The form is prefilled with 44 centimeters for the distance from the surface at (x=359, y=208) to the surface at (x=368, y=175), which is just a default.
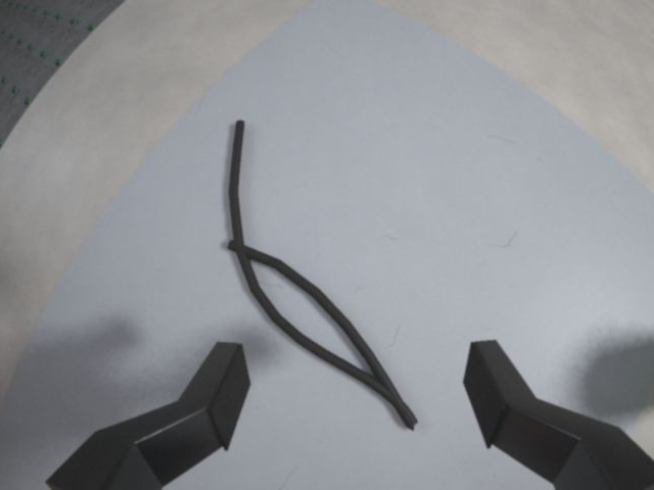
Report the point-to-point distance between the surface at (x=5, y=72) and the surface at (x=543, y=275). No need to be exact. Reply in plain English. It comes to 256 centimeters.
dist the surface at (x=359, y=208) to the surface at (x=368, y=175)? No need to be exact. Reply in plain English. It comes to 2 centimeters.
